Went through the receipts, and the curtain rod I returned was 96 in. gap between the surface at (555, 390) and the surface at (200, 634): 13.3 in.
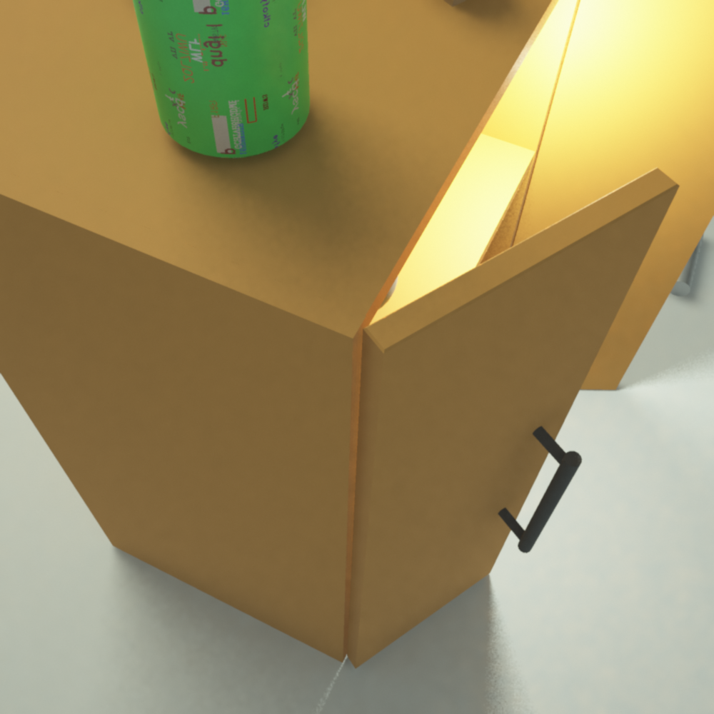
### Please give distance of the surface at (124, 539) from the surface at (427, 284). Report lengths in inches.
It comes to 11.8 in.

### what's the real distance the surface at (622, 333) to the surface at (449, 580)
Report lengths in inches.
I get 9.1 in.

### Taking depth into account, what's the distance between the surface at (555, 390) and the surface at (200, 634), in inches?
The stated value is 13.3 in.

